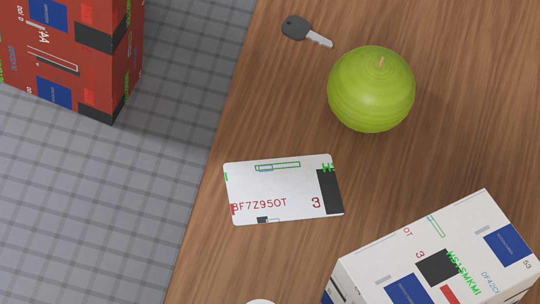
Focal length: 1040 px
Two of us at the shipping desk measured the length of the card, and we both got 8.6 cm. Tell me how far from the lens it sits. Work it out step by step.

Real size ≈ 8.6 cm, as given
Edge pixels: (227, 194), (337, 183)
Size in the image = √((337 - 227)² + (194 - 183)²) = 111 px
Distance = focal length × real size / size in the image = 1040 × 8.6 / 111 = 80.6 cm
